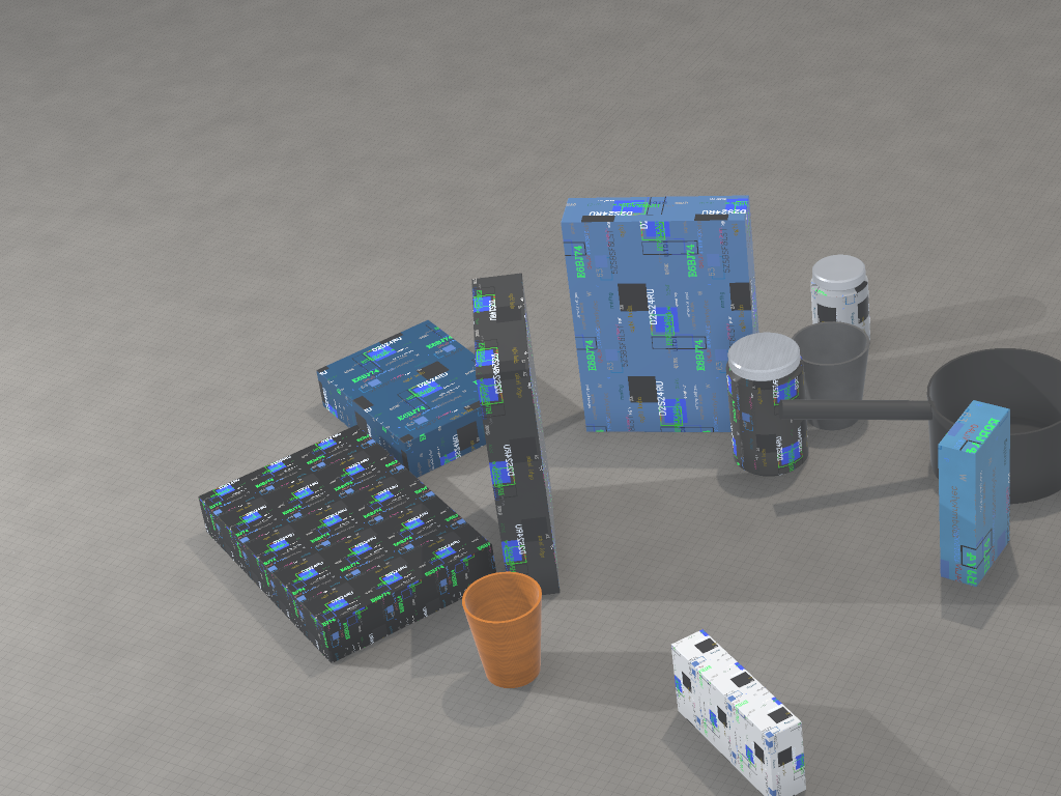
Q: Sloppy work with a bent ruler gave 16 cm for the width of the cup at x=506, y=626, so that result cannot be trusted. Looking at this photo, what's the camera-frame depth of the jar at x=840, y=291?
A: The jar at x=840, y=291 sits 280 cm from the camera.
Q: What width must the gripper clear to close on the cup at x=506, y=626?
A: The true width of the cup at x=506, y=626 is 7 cm.
